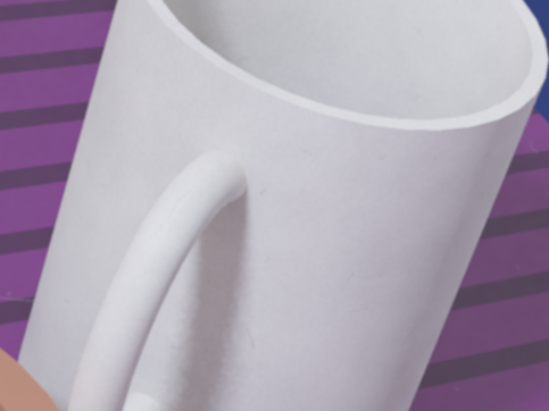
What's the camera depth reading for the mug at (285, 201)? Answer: approximately 42.7 cm
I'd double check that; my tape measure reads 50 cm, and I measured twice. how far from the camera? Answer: 50 cm
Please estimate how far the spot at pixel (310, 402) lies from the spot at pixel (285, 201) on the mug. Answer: approximately 5.8 cm
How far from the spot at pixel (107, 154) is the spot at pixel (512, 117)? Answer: approximately 9.1 cm
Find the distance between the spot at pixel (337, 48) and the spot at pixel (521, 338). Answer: approximately 11.8 cm
